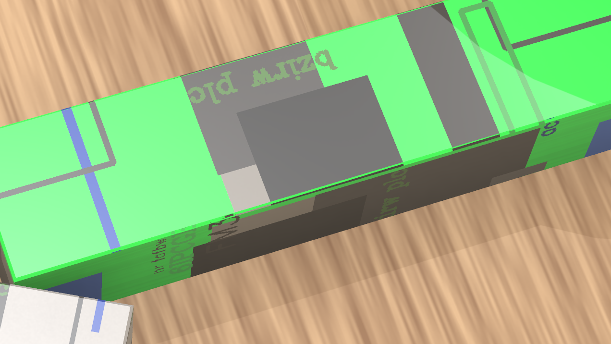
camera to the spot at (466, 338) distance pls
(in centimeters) 70.8 cm
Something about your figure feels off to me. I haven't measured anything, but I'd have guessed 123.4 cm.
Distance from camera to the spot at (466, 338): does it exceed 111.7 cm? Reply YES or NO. NO
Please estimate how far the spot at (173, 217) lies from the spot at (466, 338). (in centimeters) 9.7 cm
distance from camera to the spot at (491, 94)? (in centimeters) 69.9 cm
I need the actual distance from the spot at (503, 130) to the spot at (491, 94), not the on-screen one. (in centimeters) 1.2 cm
